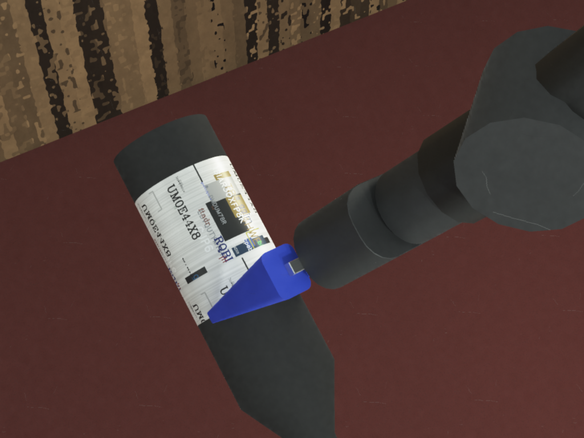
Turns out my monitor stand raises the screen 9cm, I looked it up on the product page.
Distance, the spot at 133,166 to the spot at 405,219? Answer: approx. 26cm
